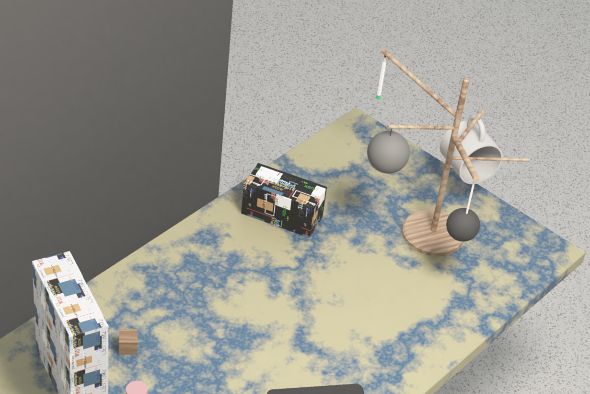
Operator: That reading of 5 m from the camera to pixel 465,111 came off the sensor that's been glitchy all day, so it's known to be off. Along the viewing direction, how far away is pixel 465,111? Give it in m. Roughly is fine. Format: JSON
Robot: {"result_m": 3.9}
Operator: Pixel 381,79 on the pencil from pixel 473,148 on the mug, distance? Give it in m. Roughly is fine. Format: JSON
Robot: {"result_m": 0.2}
